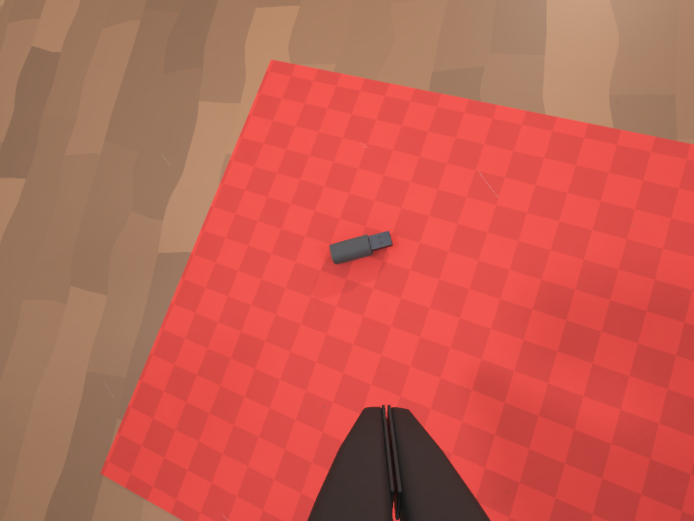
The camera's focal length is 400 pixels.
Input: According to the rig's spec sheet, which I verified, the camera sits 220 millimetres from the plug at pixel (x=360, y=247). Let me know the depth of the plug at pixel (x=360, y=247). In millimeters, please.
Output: 220 mm
